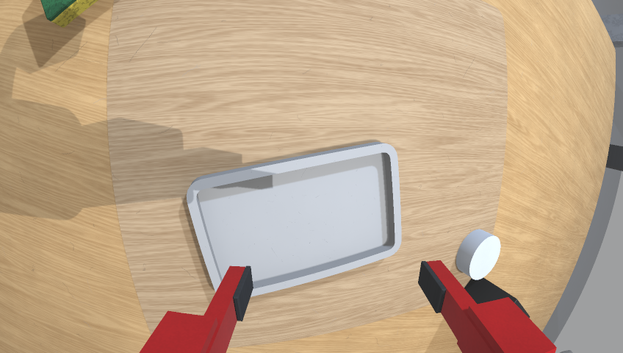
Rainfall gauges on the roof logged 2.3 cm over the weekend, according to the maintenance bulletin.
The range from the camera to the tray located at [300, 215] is 23 cm.
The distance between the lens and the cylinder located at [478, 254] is 28 cm.
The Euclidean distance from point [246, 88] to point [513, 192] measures 35 cm.
